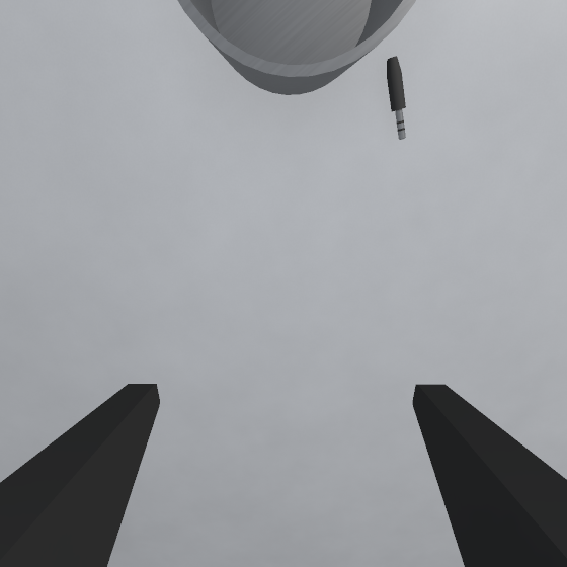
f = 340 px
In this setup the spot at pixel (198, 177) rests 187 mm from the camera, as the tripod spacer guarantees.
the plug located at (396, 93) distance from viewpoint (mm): 164
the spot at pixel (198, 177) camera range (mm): 187
